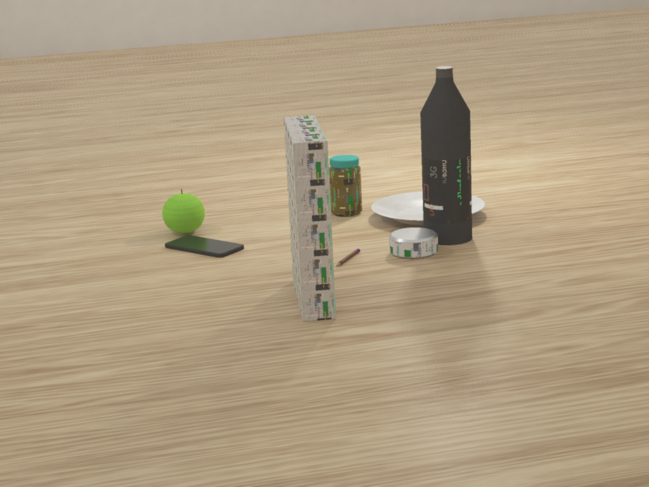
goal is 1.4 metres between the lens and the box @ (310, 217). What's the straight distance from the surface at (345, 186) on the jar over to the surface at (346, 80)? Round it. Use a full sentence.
Measured in 3D, the distance from the surface at (345, 186) on the jar to the surface at (346, 80) is 1.7 metres.
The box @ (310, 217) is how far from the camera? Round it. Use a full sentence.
The distance from the camera to the box @ (310, 217) is 1.9 metres.
